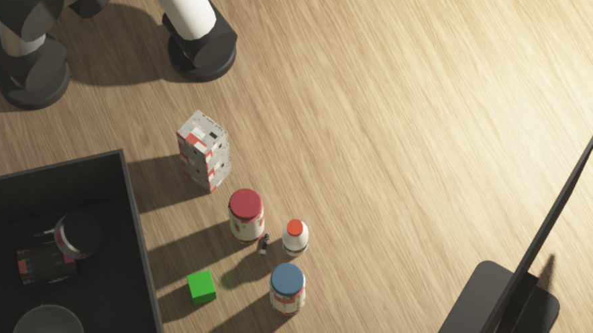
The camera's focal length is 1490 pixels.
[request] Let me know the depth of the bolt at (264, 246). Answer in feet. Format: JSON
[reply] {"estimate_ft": 9.1}
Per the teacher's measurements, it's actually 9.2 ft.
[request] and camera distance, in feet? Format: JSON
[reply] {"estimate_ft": 9.2}
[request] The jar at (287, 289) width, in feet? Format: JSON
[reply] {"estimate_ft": 0.2}
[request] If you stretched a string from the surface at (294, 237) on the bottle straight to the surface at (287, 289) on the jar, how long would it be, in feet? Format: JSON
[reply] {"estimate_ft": 0.4}
